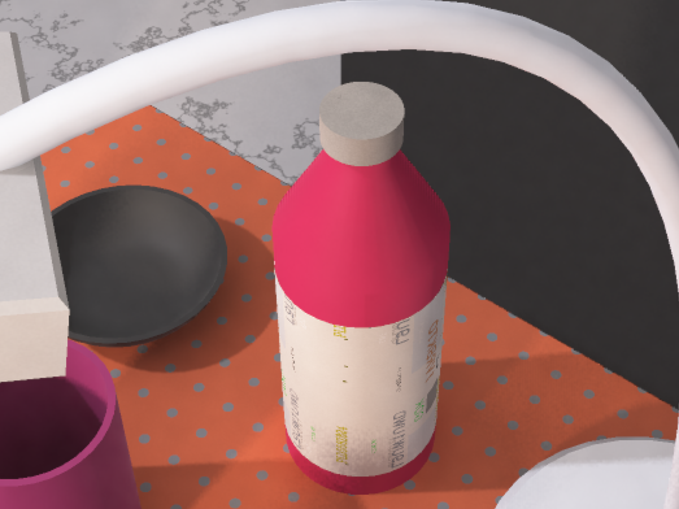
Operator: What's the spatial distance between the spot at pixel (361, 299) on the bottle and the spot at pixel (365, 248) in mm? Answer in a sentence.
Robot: Taking depth into account, the spot at pixel (361, 299) on the bottle and the spot at pixel (365, 248) are 20 mm apart.
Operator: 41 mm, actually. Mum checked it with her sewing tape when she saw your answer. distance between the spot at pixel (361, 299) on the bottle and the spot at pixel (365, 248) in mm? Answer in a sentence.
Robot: The spot at pixel (361, 299) on the bottle and the spot at pixel (365, 248) are 41 mm apart.
